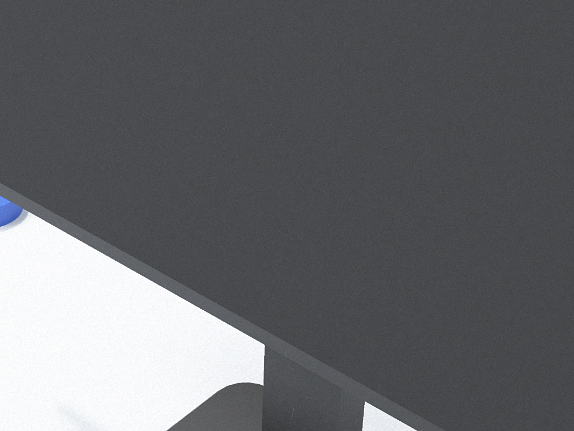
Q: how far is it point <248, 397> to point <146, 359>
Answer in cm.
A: About 8.7 centimetres
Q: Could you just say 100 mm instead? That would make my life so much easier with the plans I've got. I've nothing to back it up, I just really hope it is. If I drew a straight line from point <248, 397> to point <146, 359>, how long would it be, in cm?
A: About 8.7 centimetres
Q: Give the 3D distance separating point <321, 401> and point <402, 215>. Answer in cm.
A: About 16.1 centimetres
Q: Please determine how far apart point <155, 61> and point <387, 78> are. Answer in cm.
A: About 15.2 centimetres
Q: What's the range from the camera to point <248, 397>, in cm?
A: About 91.3 centimetres
